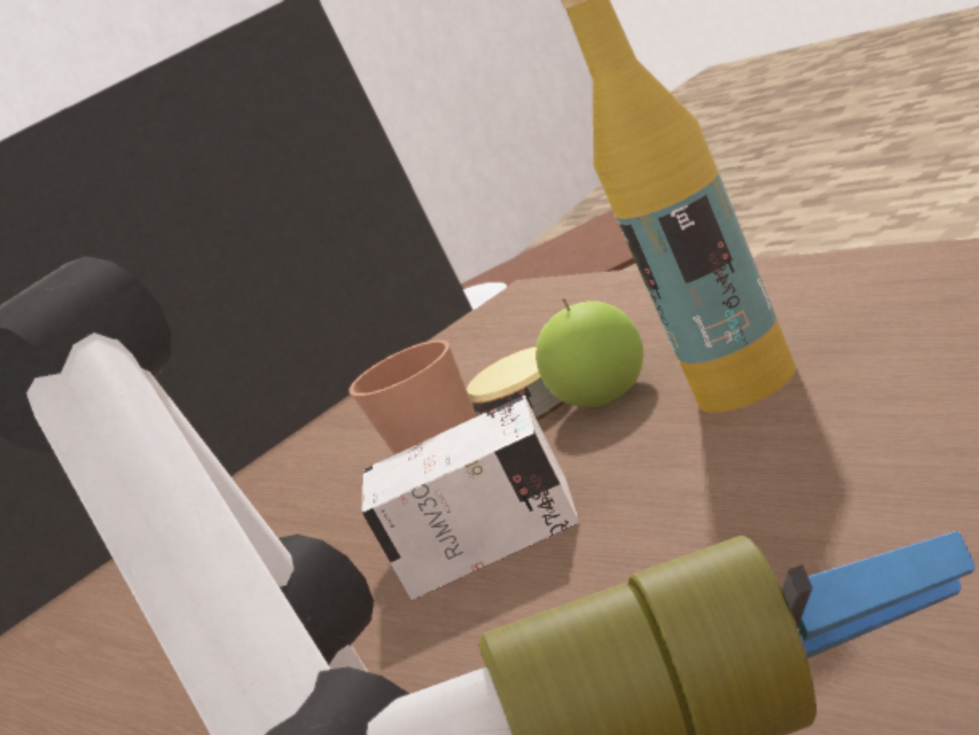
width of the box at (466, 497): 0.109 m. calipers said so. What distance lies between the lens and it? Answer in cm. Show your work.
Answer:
Real span = 10.9 cm (given)
Endpoints: (376, 540), (554, 457)
Apparent span = sqrt((554 - 376)^2 + (540 - 457)^2) = 196 px
Focal length ≈ 1540 px
Distance = focal length * real span / apparent span = 1540 * 10.9 / 196 = 85.6 cm
